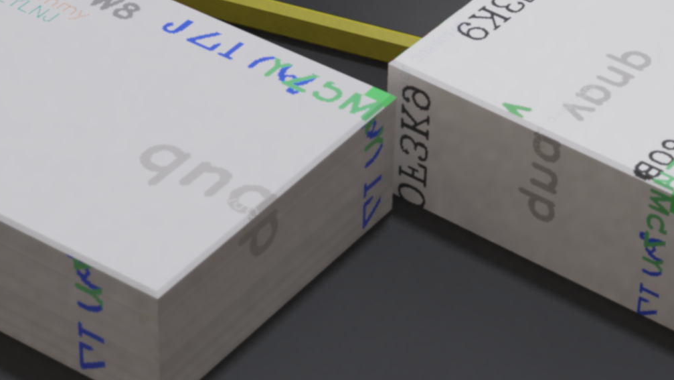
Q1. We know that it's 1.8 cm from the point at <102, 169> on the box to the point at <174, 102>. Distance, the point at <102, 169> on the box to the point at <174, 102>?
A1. 1.8 cm.

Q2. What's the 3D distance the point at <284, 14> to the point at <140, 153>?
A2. 6.3 cm.

